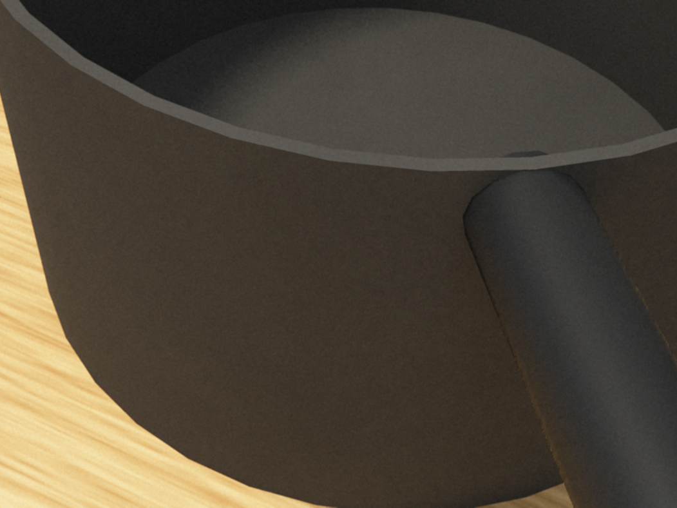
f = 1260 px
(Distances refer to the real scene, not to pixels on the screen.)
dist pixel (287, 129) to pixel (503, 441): 13.9 cm
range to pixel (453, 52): 41 cm
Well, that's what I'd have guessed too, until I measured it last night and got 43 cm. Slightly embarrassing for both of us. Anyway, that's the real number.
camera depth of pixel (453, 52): 43 cm
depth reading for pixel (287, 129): 40.1 cm
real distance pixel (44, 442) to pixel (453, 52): 19.5 cm
